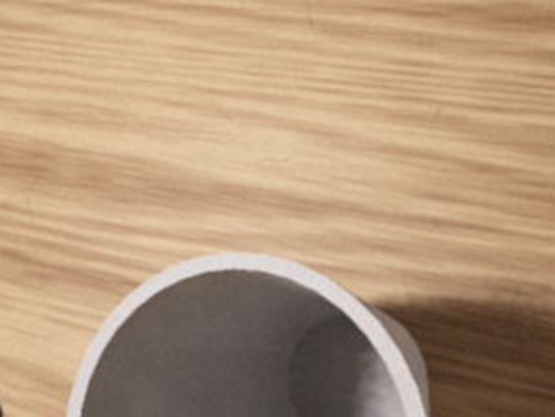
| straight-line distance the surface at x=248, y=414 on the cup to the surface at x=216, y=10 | 15.1 cm |
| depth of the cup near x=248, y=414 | 18.2 cm |
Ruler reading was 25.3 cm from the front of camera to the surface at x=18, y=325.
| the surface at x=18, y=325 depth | 25.3 cm |
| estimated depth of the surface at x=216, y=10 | 24.4 cm |
